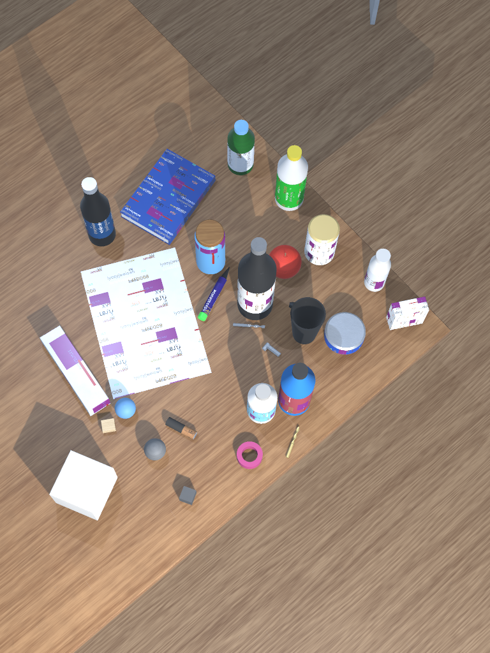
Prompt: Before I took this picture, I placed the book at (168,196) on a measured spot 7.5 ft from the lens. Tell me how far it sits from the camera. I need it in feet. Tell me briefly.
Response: Depth: 7.5 ft.

